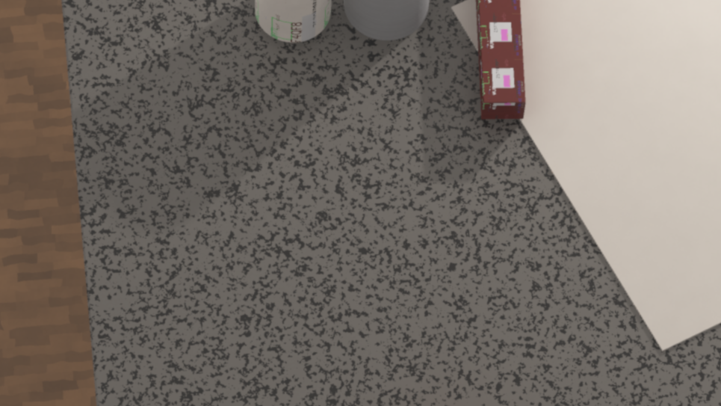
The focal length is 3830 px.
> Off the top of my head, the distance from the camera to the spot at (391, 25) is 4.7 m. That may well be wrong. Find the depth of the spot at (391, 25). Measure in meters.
3.85 m
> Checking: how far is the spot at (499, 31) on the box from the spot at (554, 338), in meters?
0.33 m
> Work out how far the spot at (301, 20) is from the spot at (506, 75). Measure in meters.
0.21 m
